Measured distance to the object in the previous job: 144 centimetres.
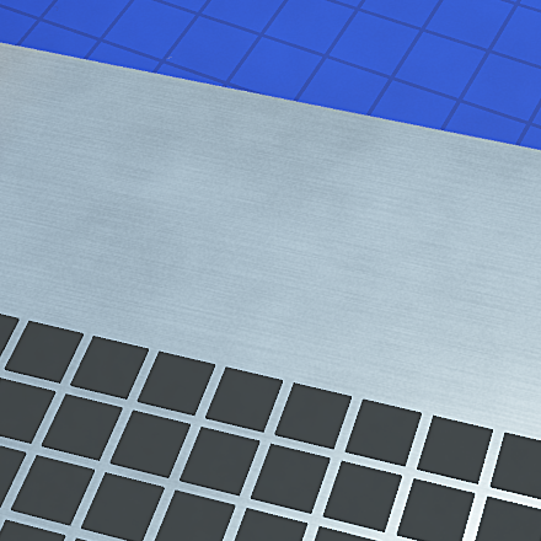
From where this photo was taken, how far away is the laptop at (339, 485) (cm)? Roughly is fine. 39 centimetres
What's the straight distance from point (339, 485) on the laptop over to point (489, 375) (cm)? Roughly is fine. 5 centimetres
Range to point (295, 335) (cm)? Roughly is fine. 42 centimetres
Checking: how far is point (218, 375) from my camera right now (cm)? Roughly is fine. 42 centimetres
